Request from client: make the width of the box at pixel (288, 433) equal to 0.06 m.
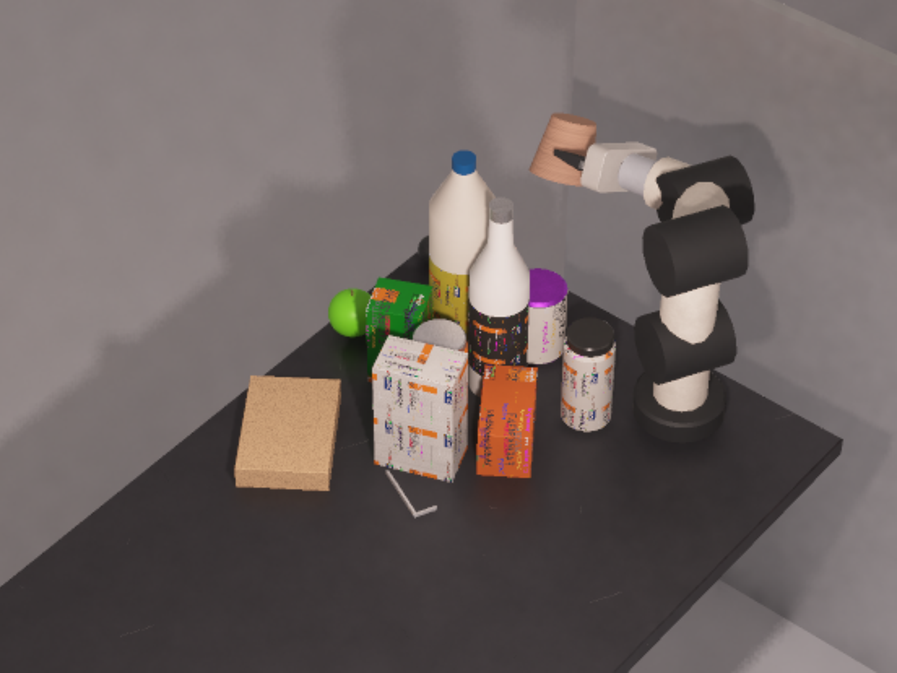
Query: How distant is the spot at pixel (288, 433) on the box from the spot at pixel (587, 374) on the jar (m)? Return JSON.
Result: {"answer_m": 0.38}
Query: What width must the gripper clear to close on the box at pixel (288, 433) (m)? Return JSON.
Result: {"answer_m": 0.12}
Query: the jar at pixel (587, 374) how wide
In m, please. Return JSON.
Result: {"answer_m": 0.06}
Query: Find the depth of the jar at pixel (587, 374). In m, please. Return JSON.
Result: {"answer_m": 3.05}
